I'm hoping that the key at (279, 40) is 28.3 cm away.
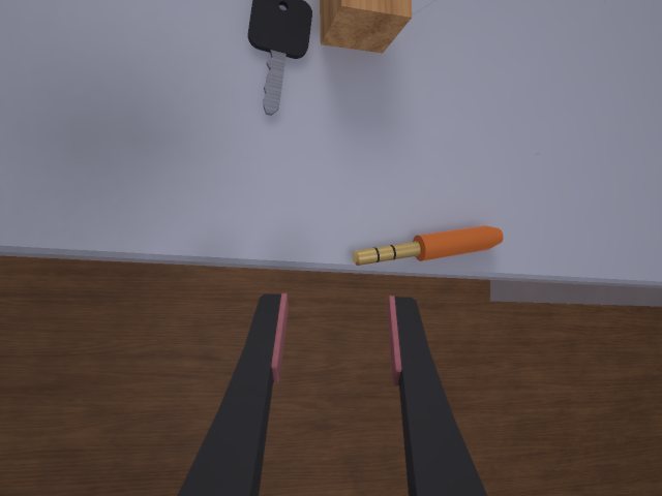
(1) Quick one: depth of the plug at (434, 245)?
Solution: approx. 19.9 cm
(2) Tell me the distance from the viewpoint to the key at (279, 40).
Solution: approx. 19.6 cm
